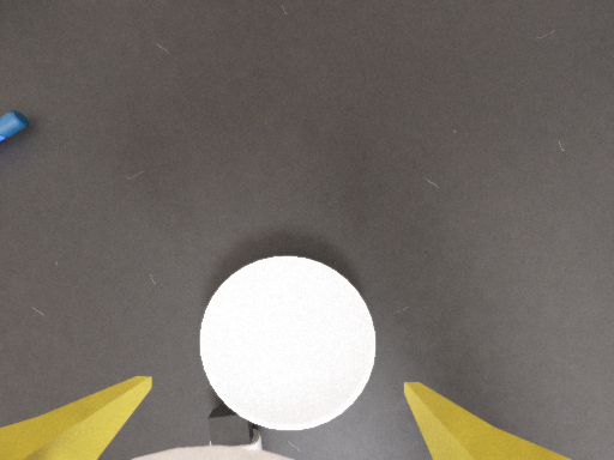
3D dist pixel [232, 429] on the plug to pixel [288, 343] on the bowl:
5.4 centimetres.
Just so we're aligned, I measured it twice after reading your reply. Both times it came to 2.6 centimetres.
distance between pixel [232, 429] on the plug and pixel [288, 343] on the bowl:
2.6 centimetres.
